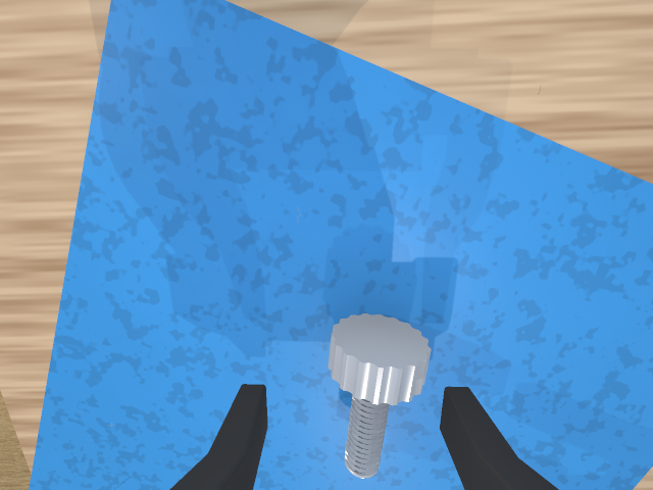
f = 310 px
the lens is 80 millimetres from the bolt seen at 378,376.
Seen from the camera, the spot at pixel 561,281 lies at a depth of 103 millimetres.
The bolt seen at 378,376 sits 80 millimetres from the camera.
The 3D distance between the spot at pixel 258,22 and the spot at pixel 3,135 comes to 84 millimetres.
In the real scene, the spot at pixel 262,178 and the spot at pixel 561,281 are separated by 102 millimetres, point to point.
